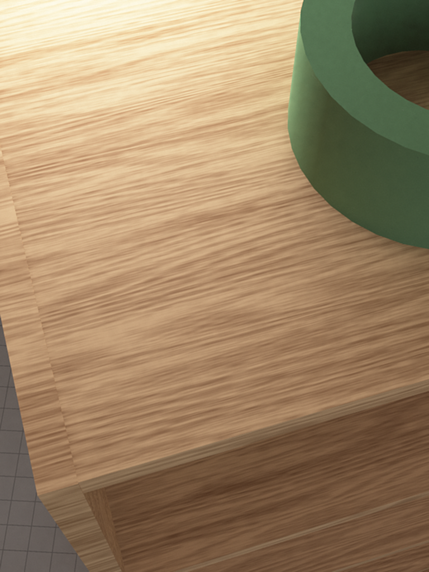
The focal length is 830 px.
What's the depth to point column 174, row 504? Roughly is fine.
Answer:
about 43 cm
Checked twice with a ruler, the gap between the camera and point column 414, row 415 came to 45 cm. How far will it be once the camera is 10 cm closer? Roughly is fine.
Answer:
35 cm
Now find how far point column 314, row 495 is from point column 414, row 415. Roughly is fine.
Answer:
about 7 cm
